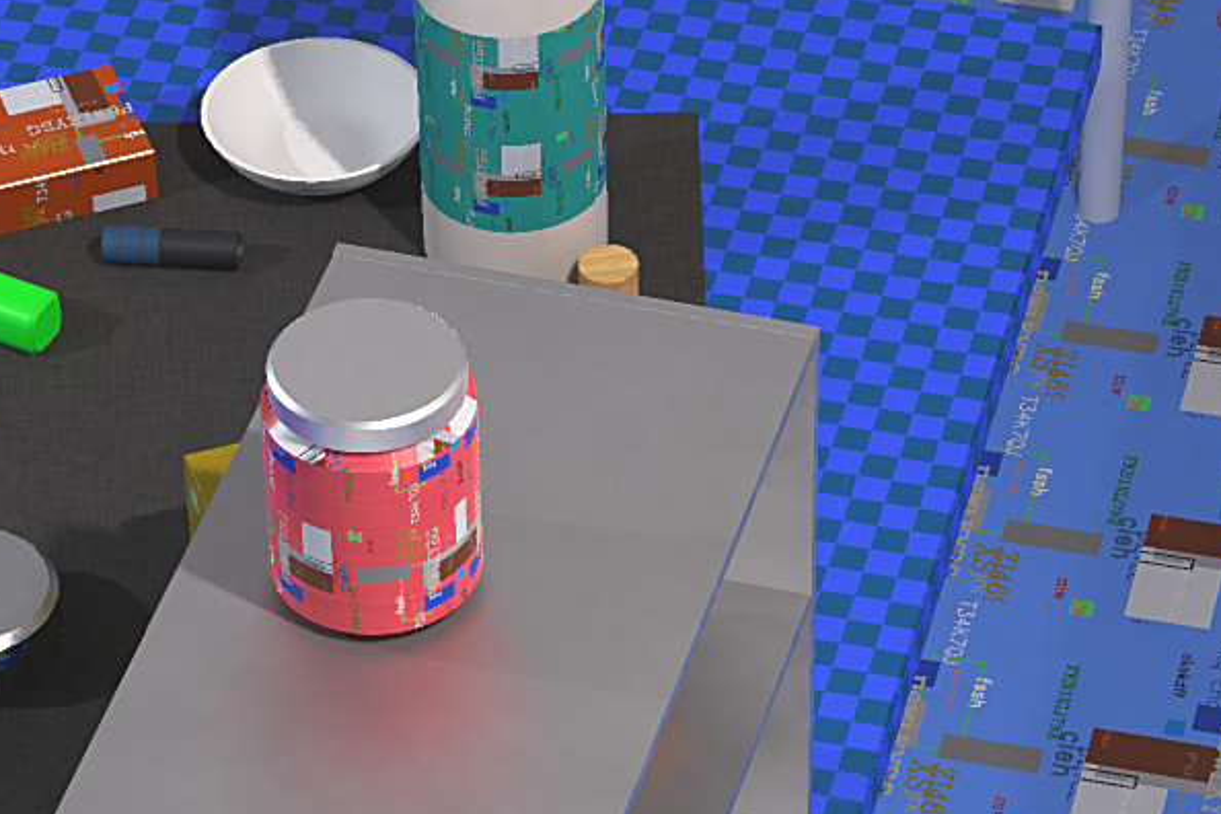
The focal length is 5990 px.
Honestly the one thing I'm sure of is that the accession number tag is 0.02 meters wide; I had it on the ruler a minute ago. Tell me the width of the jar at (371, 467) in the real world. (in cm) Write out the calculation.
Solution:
Depth ≈ 221.0 cm
Endpoints: (266, 473), (477, 459)
Apparent size = √((477 - 266)² + (473 - 459)²) = 211 px
Physical size = depth · apparent size / focal length = 221.0 · 211 / 5990 = 7.8 cm
